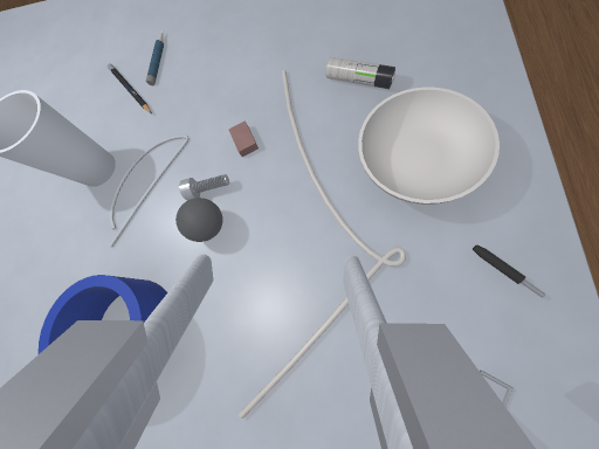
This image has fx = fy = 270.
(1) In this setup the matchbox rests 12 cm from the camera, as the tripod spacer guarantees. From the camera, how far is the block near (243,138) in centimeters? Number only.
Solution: 29.6
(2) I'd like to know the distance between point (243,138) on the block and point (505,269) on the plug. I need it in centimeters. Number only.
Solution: 27.1
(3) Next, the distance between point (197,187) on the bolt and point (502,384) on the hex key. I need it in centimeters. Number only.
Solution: 31.2
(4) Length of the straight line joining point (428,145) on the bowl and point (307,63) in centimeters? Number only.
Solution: 17.3
